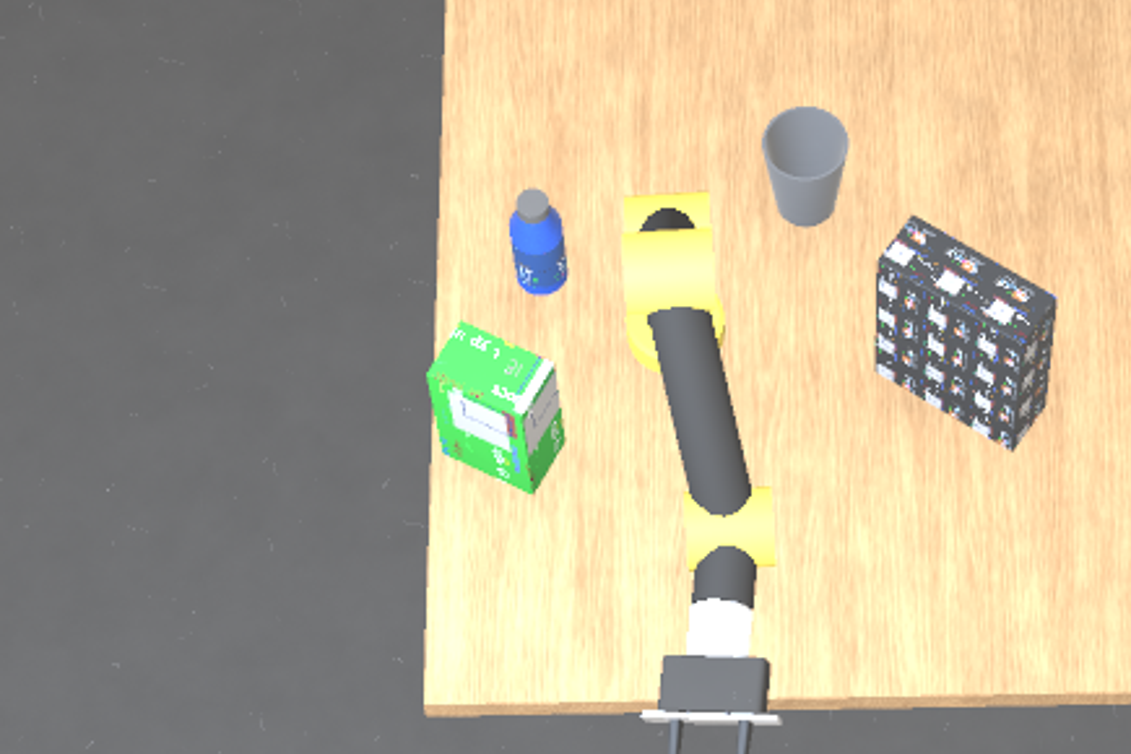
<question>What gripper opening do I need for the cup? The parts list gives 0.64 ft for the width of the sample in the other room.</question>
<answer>0.2 ft</answer>
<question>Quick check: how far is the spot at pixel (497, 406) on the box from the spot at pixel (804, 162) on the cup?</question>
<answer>1.4 ft</answer>
